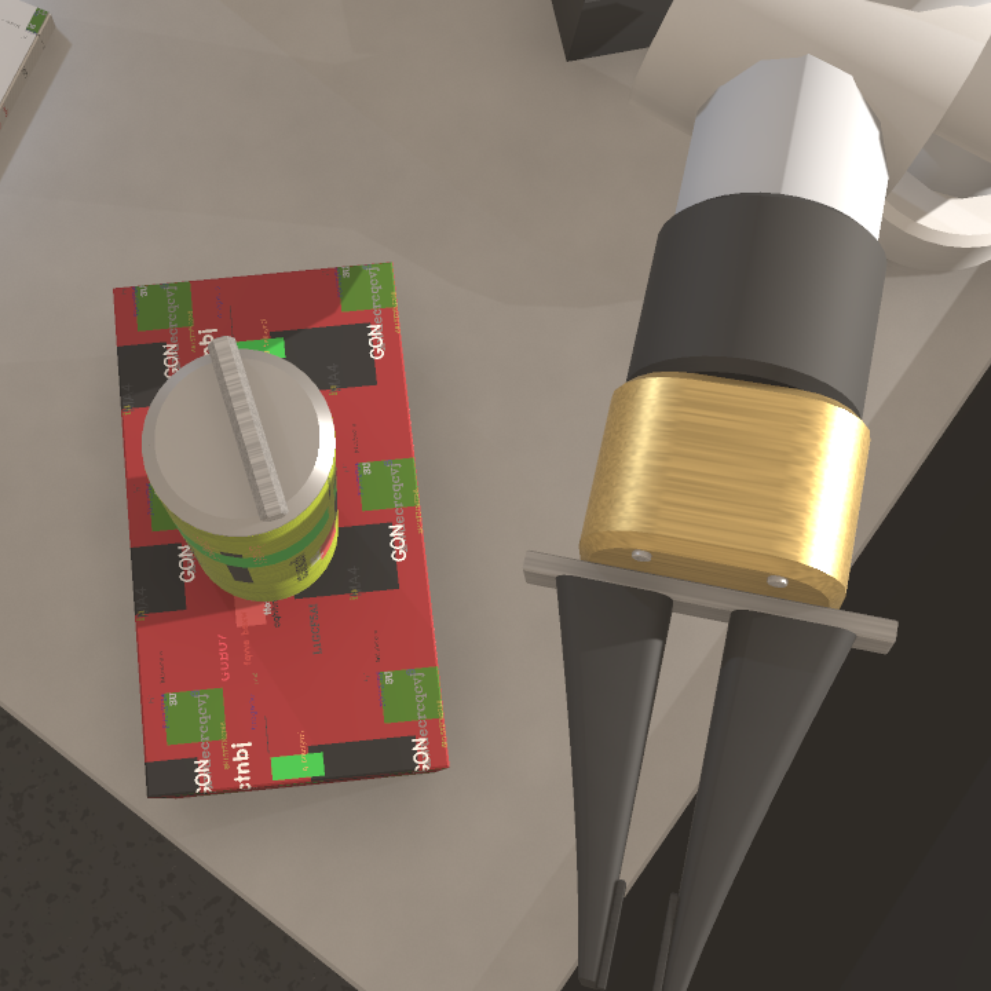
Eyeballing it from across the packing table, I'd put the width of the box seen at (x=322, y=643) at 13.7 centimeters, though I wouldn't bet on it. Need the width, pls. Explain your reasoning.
Distance ≈ 51.0 cm
Endpoints: (130, 544), (420, 517)
Span in pixels = √((420 − 130)² + (544 − 517)²) = 291 px
Focal length ≈ 1400 px
True span = distance × span in pixels / focal length = 51.0 × 291 / 1400 = 10.6 cm
